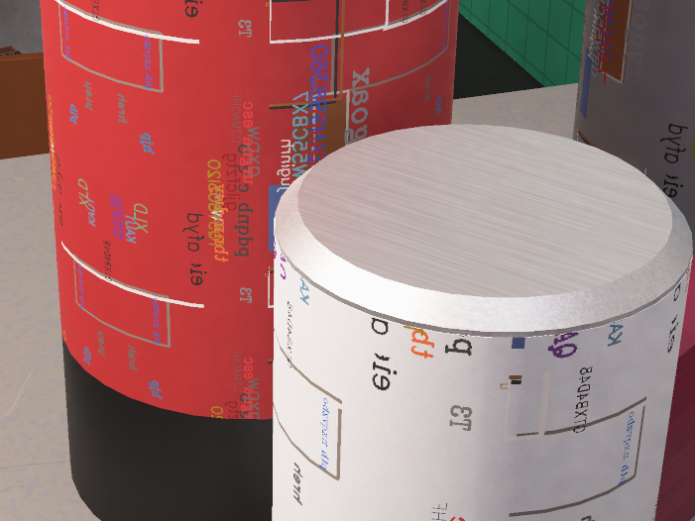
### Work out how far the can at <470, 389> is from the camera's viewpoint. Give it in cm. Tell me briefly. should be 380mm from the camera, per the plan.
Somewhere near 28.5 cm.

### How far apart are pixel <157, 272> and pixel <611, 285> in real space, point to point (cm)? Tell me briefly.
Around 10.9 cm.

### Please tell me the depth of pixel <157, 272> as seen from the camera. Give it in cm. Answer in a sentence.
I'd estimate 35.9 cm.

